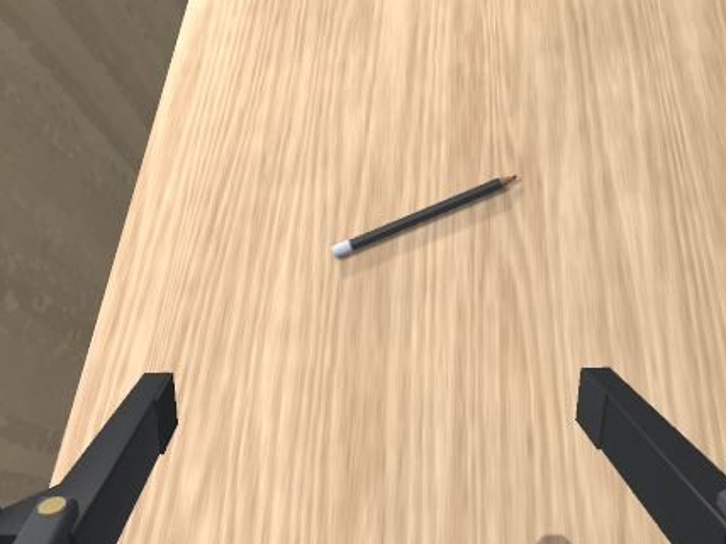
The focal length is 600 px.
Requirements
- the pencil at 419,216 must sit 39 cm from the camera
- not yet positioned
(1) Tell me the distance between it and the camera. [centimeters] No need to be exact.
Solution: About 35 cm
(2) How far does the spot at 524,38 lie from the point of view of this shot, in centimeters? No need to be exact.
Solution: About 40 cm
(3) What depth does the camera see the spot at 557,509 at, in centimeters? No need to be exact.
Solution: About 28 cm
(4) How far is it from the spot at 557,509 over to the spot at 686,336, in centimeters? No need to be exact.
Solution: About 11 cm
